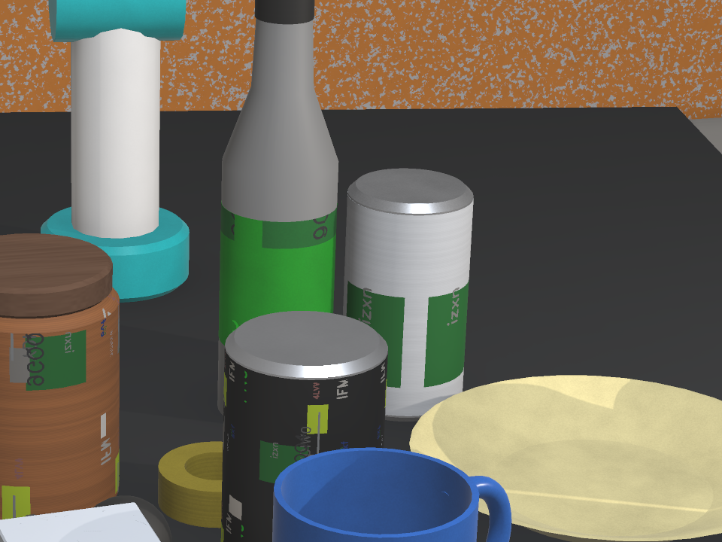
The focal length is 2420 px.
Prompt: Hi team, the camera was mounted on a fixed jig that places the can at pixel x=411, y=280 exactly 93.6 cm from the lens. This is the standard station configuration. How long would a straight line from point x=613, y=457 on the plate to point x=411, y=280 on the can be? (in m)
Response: The straight-line distance between point x=613, y=457 on the plate and point x=411, y=280 on the can is 0.103m.

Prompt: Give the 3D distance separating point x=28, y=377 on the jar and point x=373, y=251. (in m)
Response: Taking depth into account, point x=28, y=377 on the jar and point x=373, y=251 are 0.164m apart.

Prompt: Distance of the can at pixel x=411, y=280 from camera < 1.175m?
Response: Yes.

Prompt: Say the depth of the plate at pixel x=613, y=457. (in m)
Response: Seen from the camera, the plate at pixel x=613, y=457 lies at a depth of 0.929m.

